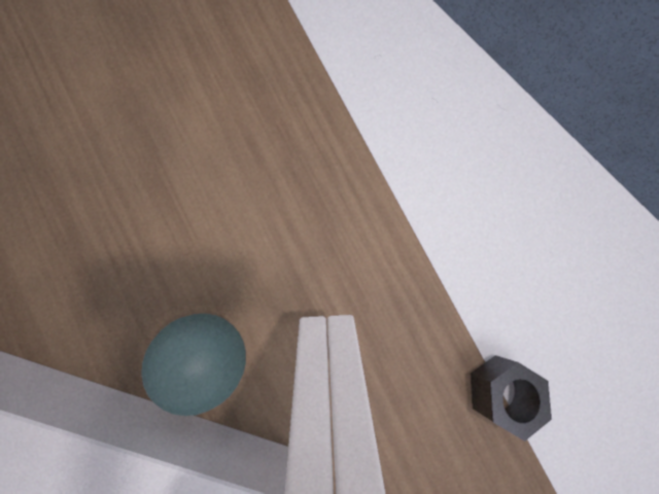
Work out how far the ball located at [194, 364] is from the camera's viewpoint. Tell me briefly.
The ball located at [194, 364] sits about 10.5 centimeters away.
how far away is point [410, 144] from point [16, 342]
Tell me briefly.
Roughly 22.3 centimeters.
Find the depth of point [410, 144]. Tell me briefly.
About 17.7 centimeters.
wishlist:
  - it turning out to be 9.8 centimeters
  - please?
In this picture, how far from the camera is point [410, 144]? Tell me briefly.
The camera is 17.7 centimeters from point [410, 144].
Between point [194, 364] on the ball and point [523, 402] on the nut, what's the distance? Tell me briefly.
Estimated: 16.5 centimeters.
